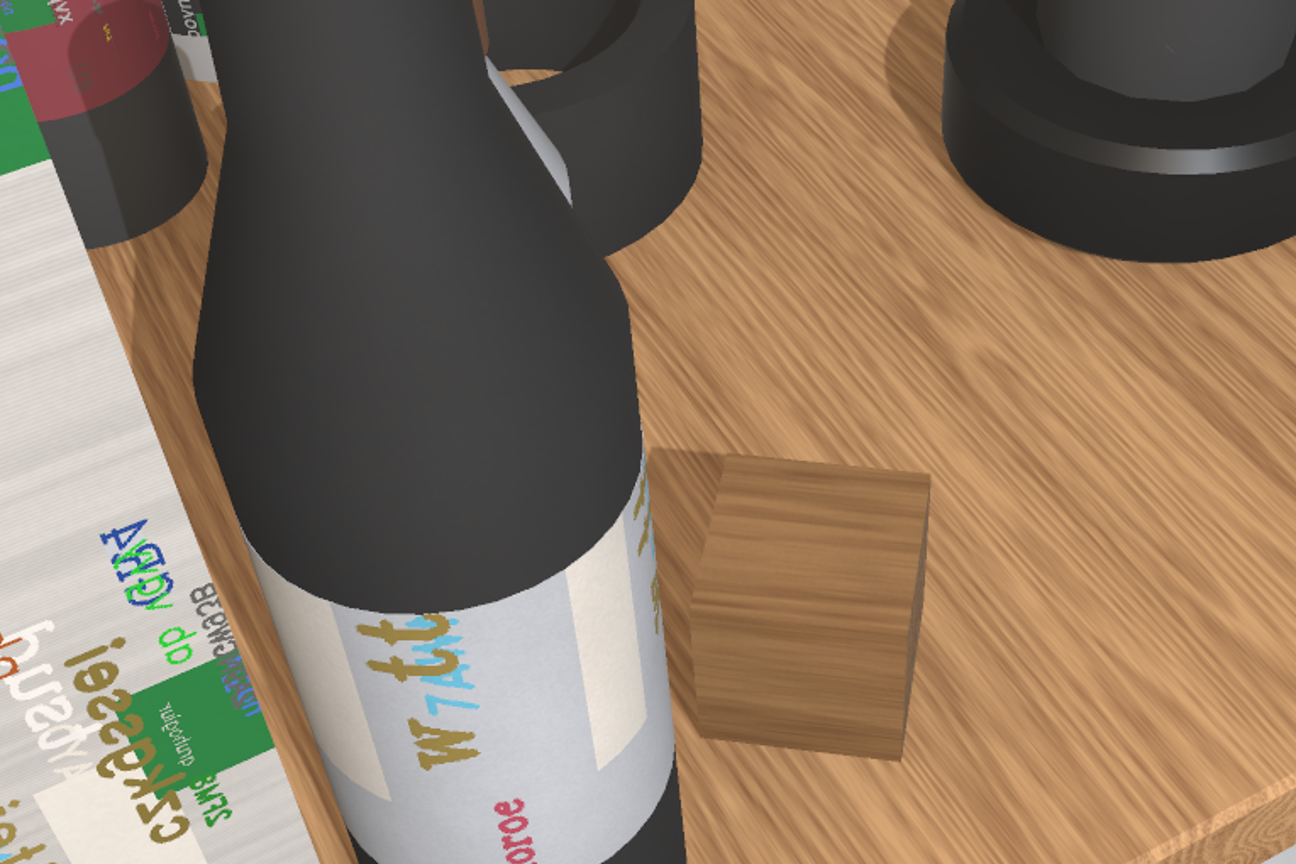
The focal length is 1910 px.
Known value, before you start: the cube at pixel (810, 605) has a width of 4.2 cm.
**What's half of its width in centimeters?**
2.1 cm

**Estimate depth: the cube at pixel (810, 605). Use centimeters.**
35.2 cm

